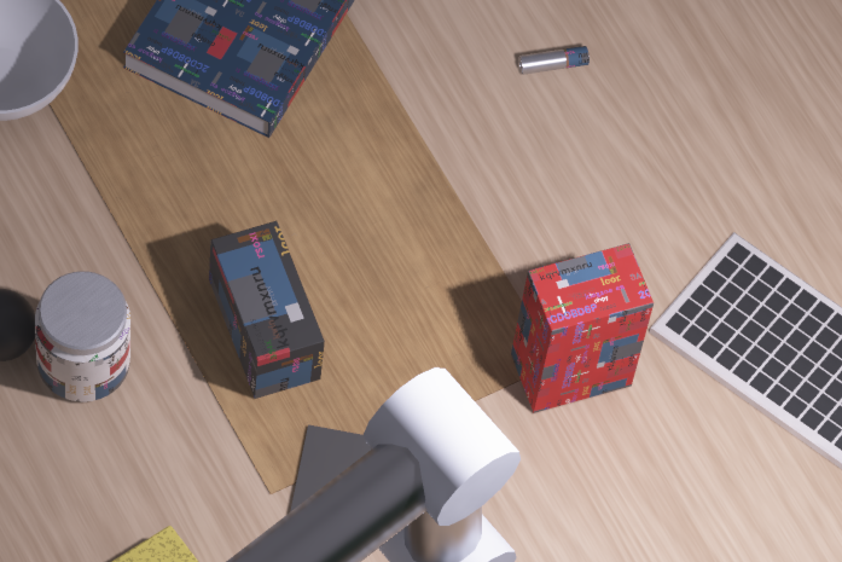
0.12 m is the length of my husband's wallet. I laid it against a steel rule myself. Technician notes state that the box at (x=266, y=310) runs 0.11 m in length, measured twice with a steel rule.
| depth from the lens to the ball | 2.63 m. |
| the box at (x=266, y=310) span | 0.11 m. |
